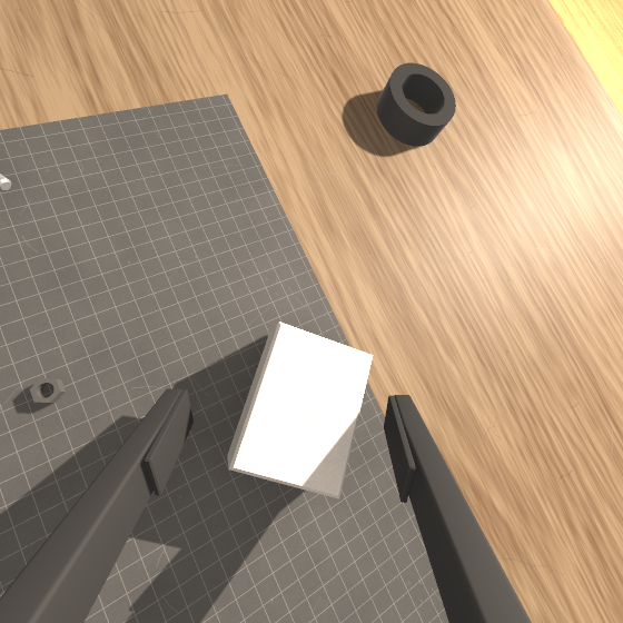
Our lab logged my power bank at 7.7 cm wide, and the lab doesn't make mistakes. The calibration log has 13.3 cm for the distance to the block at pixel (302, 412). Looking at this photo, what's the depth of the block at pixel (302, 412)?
13.3 cm
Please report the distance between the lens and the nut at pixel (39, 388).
13.5 cm
